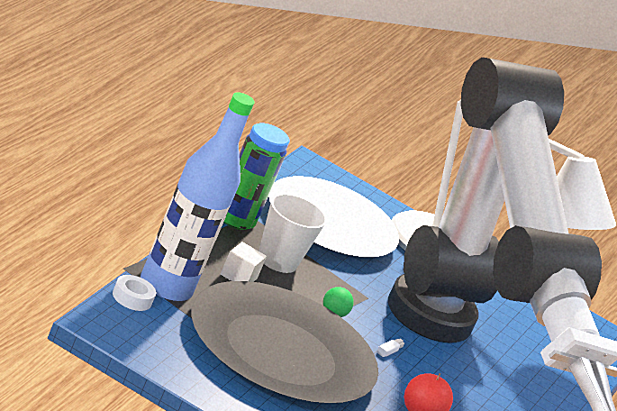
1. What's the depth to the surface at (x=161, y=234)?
Somewhere near 11.4 feet.
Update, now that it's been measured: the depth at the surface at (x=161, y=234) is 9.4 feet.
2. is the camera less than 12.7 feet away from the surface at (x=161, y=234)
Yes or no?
Yes
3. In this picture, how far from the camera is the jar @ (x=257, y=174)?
The camera is 10 feet from the jar @ (x=257, y=174).
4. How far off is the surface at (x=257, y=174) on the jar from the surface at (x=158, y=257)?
0.7 feet
